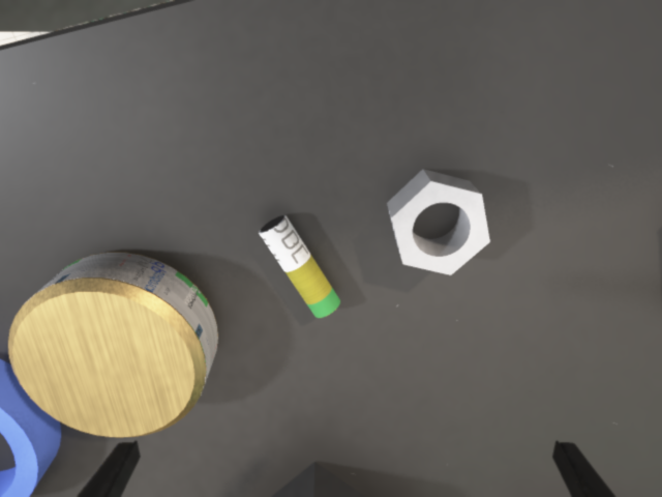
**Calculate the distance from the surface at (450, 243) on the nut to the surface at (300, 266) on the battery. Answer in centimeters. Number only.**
6.8

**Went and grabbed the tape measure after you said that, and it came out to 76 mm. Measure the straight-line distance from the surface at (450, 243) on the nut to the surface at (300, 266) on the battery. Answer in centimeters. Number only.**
7.6

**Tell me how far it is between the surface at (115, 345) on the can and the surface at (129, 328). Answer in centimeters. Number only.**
1.2

